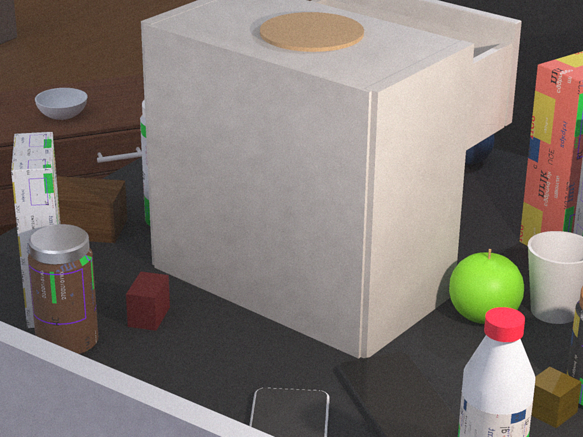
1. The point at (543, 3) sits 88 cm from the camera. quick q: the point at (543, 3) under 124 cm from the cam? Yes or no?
yes
